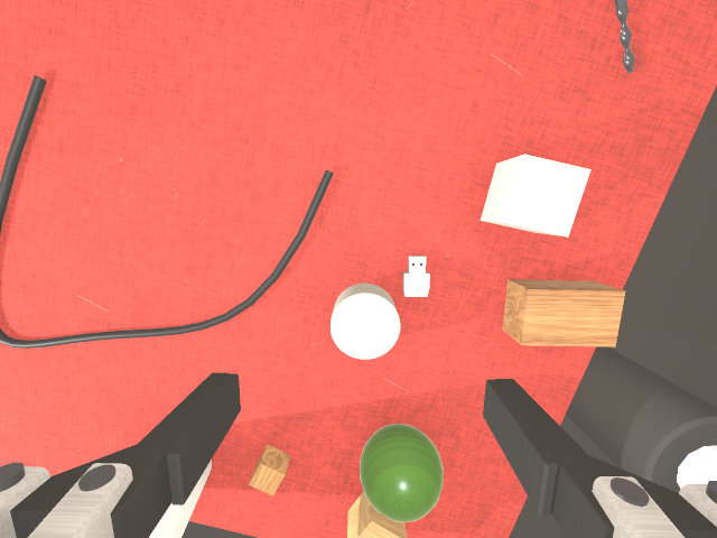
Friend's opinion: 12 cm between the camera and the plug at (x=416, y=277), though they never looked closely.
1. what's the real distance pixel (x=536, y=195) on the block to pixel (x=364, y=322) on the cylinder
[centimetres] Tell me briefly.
About 12.7 cm apart.
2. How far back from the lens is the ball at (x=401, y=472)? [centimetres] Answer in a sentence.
I'd estimate 20.2 cm.
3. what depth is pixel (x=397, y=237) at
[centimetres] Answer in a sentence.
That's 22.7 cm.
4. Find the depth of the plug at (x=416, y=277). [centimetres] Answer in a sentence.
The camera is 22.4 cm from the plug at (x=416, y=277).
